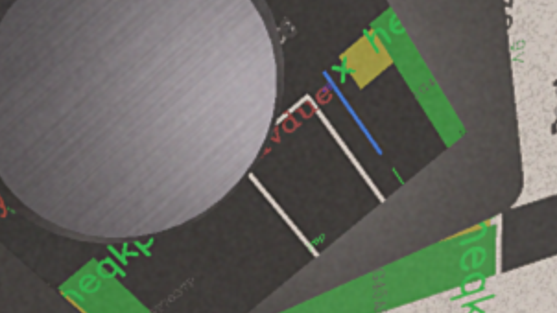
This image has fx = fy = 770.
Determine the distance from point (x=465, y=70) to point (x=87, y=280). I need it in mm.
163
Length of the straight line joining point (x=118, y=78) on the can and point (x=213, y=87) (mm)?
25
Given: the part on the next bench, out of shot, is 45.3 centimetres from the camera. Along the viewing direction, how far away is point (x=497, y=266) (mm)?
356
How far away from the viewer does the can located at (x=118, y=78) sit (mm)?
187
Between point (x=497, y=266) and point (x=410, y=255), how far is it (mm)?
46
